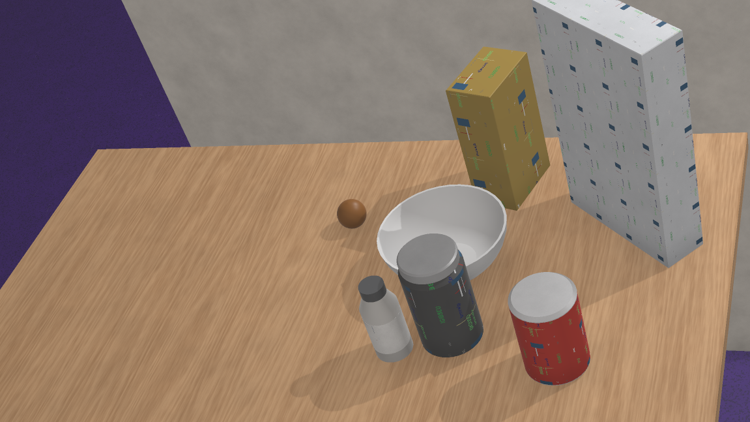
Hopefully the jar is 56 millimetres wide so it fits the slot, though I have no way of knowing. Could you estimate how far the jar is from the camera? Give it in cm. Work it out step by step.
Actual size ≈ 7.3 cm
Edges: (408, 305), (470, 285)
Size in pixels = √((470 − 408)² + (305 − 285)²) = 65 px
Focal length ≈ 1140 px
Depth = focal length × actual size ÷ size in pixels = 1140 × 7.3 ÷ 65 = 128.0 cm
